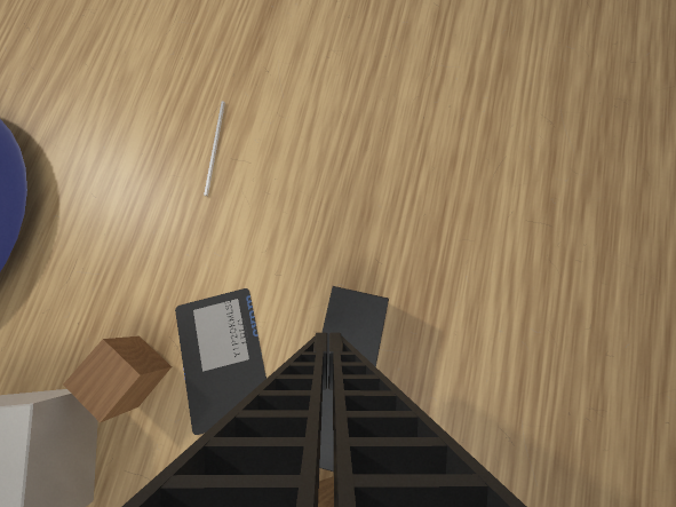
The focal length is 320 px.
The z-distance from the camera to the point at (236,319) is 218 mm.
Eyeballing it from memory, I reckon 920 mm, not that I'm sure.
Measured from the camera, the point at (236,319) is 218 mm away.
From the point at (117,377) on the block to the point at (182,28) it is 281 mm.
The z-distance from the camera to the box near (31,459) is 165 mm.
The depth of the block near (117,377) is 183 mm.
